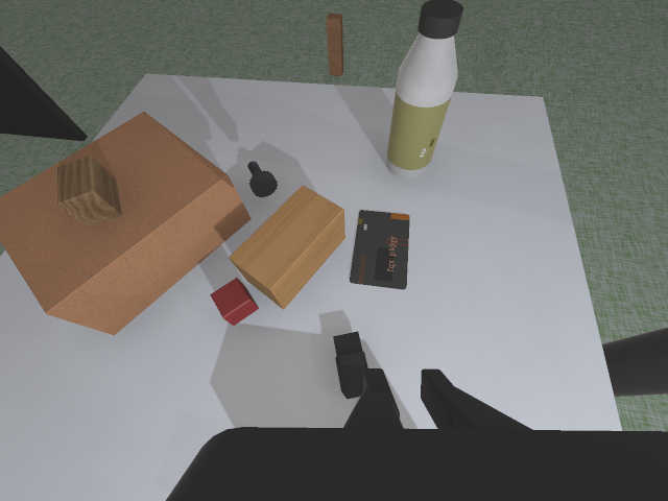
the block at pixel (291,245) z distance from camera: 0.244 m.
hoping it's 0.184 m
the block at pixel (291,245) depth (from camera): 0.244 m.
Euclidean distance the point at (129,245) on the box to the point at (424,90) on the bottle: 0.269 m.
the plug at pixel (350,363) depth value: 0.231 m.
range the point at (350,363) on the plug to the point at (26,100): 2.021 m.
